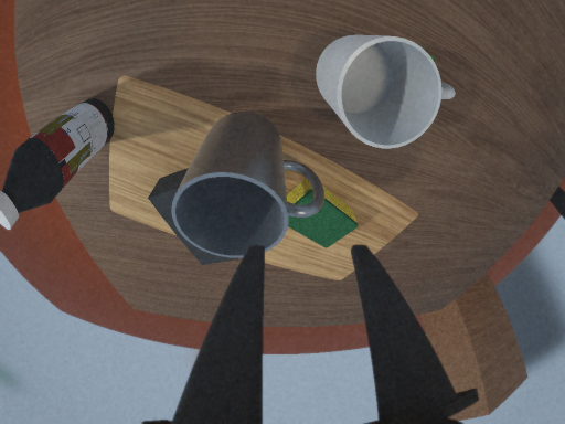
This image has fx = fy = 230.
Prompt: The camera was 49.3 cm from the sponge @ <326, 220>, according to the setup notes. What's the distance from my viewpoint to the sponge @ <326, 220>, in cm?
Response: 49.3 cm

